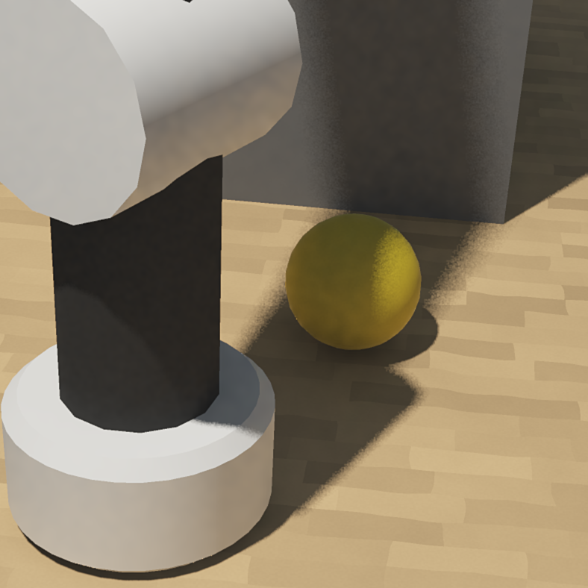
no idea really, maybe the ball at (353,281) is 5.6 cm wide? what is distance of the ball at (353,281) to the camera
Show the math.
Actual size ≈ 4.1 cm
Edges: (297, 244), (409, 319)
Apparent size = √((409 - 297)² + (319 - 244)²) = 135 px
Focal length ≈ 1360 px
Depth = focal length · actual size / apparent size = 1360 · 4.1 / 135 = 41.3 cm
